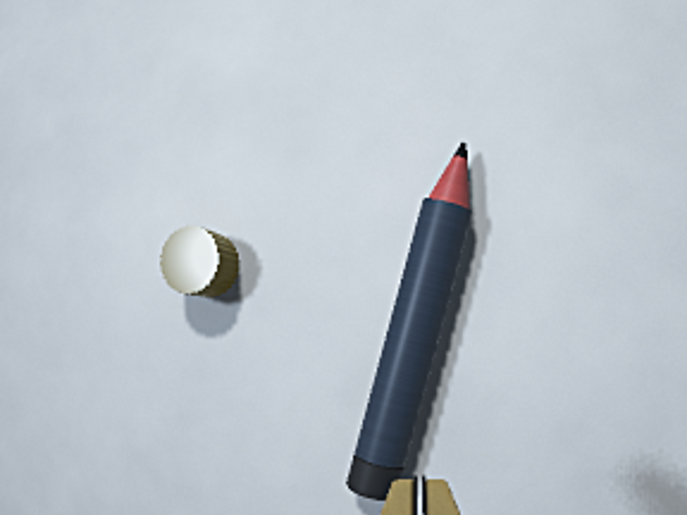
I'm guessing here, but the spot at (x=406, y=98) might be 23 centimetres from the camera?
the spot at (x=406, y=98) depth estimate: 23.9 centimetres.
